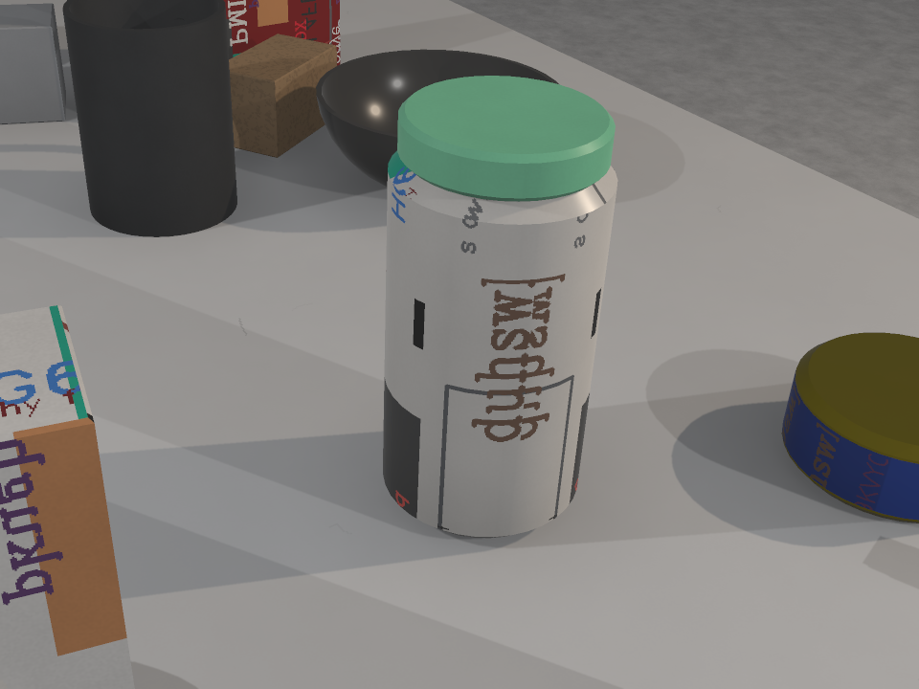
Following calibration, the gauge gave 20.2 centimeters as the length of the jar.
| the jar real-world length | 20.2 centimeters |
